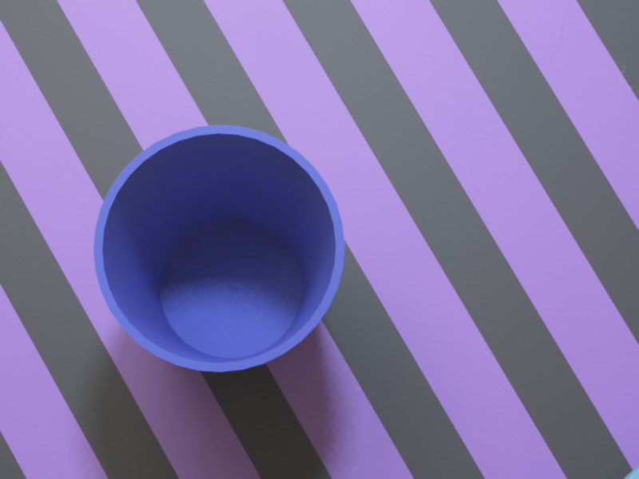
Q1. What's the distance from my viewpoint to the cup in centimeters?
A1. Around 83 centimetres.

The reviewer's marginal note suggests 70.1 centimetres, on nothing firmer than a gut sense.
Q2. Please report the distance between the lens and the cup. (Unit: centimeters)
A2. Around 83 centimetres.

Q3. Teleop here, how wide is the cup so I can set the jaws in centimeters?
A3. Around 8.6 centimetres.

